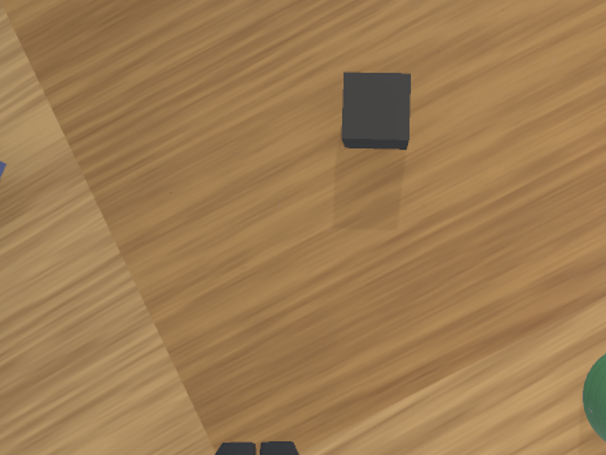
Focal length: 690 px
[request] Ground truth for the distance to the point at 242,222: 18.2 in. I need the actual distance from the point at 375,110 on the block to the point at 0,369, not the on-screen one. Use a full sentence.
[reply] A string stretched from the point at 375,110 on the block to the point at 0,369 would measure 12.1 in.
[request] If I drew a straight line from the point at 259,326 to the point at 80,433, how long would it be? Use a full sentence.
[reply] Taking depth into account, the point at 259,326 and the point at 80,433 are 5.5 in apart.
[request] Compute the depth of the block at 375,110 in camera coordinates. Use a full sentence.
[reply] The range from the camera to the block at 375,110 is 16.3 in.
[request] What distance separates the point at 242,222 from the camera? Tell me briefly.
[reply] The point at 242,222 sits 18.2 in from the camera.
